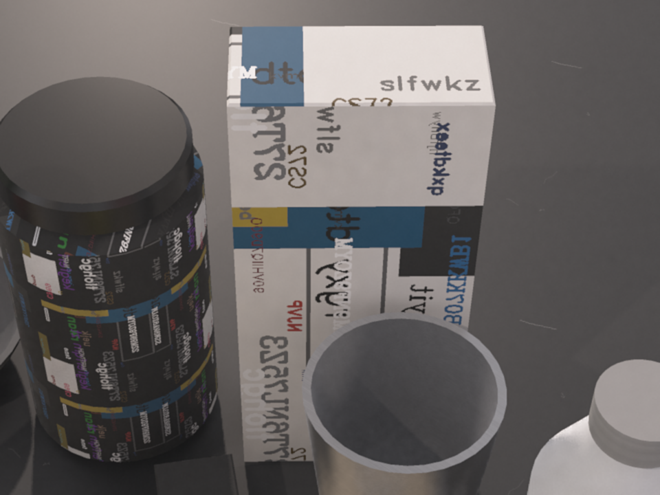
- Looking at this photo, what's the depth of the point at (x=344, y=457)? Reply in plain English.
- Along the camera's viewing axis, the point at (x=344, y=457) is 47.2 cm out.
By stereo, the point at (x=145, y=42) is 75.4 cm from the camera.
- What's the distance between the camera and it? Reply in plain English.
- The point at (x=145, y=42) sits 75.4 cm from the camera.
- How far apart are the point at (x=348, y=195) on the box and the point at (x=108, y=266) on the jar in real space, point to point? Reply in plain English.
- From the point at (x=348, y=195) on the box to the point at (x=108, y=266) on the jar it is 8.4 cm.
